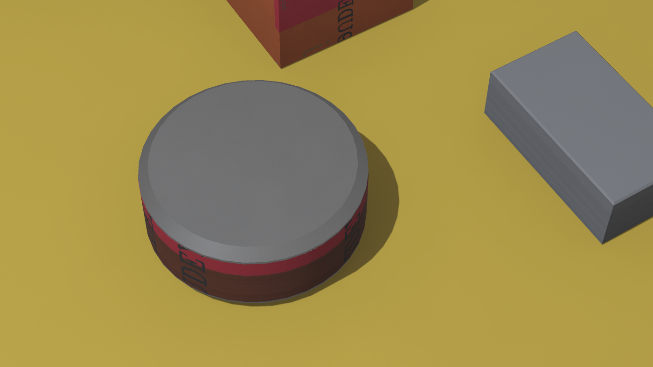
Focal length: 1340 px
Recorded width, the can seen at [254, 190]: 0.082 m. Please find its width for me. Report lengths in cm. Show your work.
Real span = 8.2 cm (your figure)
So the width is 8.2 cm.
